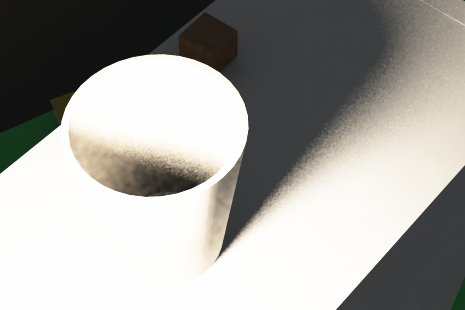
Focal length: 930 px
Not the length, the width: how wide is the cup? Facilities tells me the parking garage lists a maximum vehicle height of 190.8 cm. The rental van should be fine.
7.3 cm
